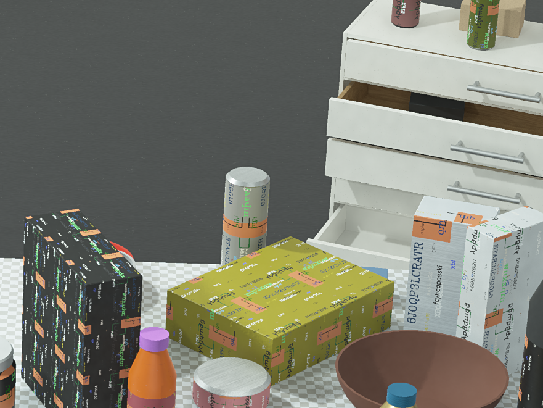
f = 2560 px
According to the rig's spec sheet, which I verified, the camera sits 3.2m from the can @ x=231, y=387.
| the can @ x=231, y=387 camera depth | 3.2m |
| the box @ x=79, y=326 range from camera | 3.1m |
